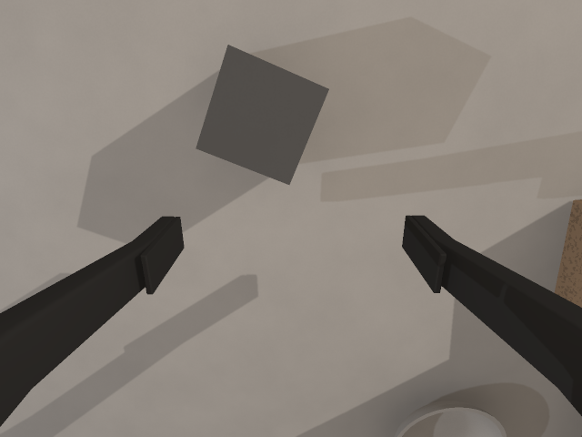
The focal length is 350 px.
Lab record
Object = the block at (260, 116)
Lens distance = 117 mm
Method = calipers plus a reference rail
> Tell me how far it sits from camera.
117 mm
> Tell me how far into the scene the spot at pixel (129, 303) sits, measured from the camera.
182 mm
